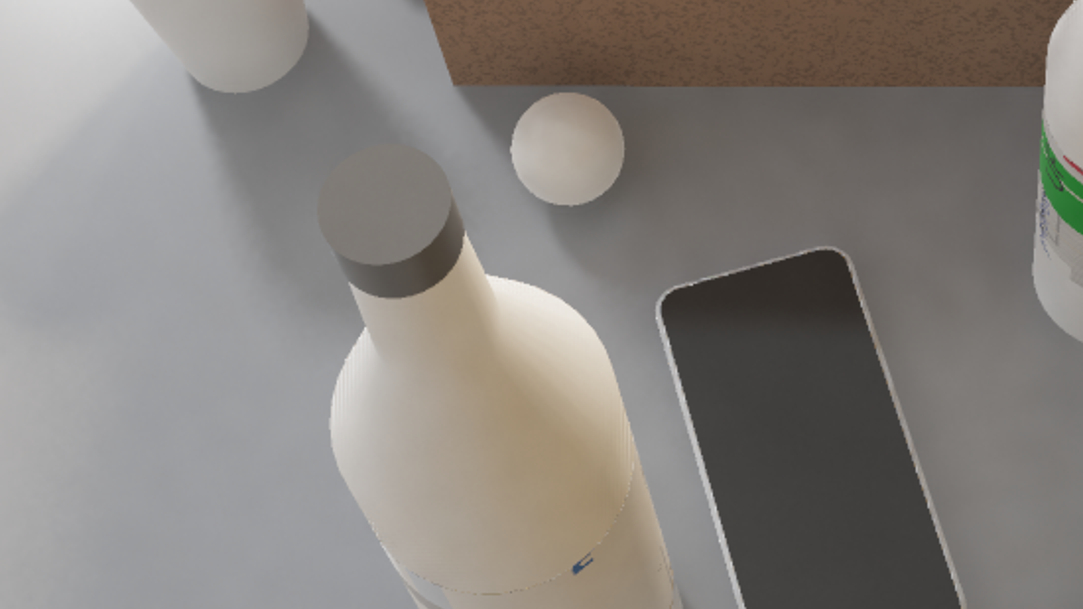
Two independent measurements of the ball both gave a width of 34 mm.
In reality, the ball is 34 mm wide.
